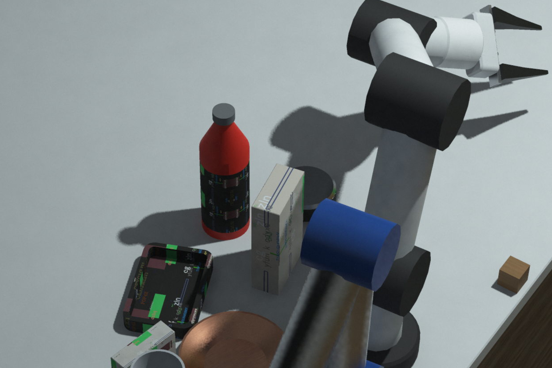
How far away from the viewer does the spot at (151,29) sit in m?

2.66 m

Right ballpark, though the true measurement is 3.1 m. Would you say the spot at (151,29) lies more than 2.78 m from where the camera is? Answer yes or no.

Yes

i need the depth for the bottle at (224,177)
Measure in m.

2.63 m

